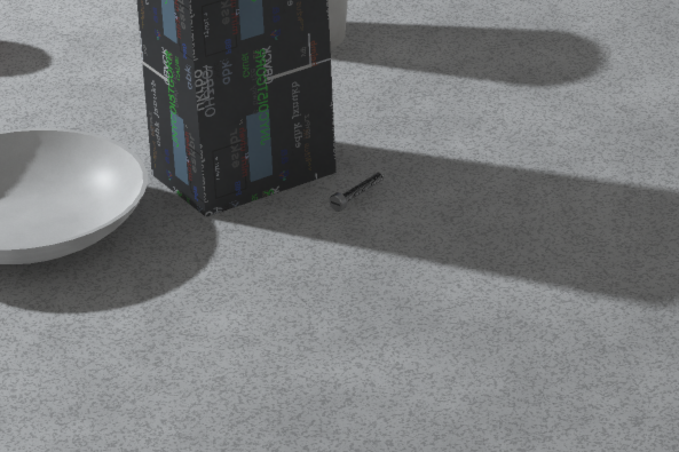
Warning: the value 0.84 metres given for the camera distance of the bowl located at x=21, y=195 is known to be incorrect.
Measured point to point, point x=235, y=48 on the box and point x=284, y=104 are 0.06 metres apart.
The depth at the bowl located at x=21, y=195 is 1.69 metres.
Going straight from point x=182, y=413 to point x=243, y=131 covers 0.25 metres.
